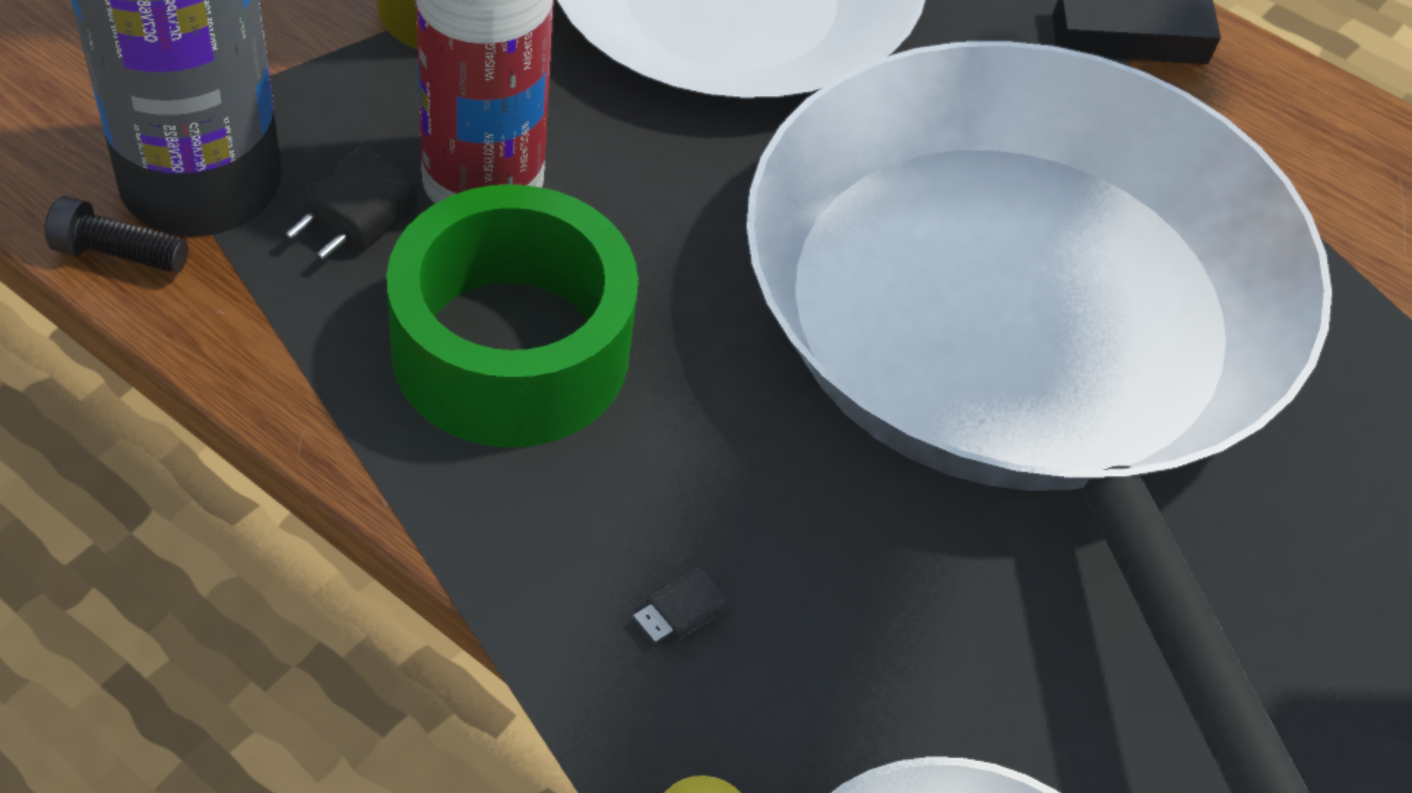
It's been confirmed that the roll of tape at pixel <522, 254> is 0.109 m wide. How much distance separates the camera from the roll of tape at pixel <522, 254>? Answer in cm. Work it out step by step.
Physical size ≈ 10.9 cm (given)
Edge pixels: (389, 305), (632, 326)
Size in pixels = sqrt((632 - 389)^2 + (326 - 305)^2) = 244 px
Focal length ≈ 1690 px
Distance = focal length * physical size / size in pixels = 1690 * 10.9 / 244 = 75.5 cm
